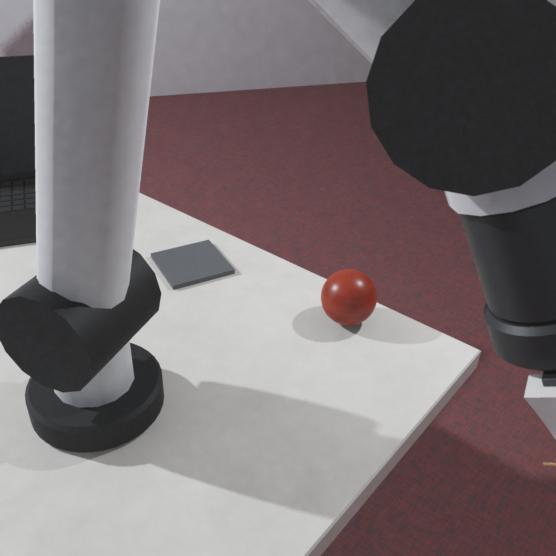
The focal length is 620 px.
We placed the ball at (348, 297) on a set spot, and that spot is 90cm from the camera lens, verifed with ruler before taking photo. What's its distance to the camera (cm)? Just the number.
90
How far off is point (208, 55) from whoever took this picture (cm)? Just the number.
501.5
